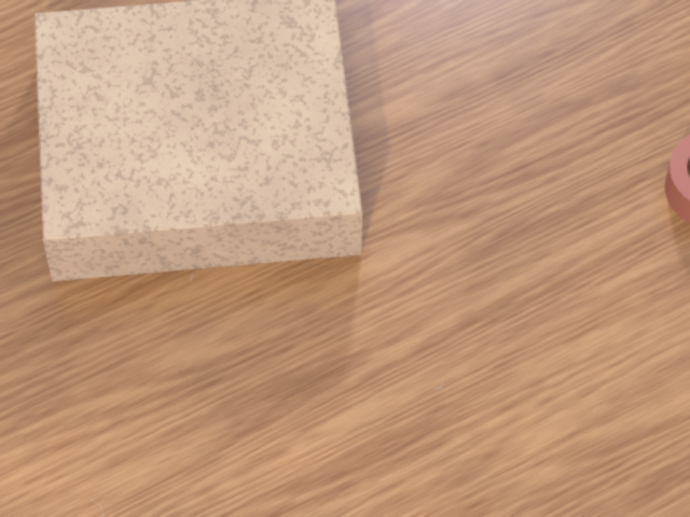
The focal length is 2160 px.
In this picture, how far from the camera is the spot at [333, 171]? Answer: 106.2 cm
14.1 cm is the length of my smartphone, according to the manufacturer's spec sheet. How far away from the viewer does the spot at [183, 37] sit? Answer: 110.3 cm
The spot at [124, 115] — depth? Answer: 107.8 cm
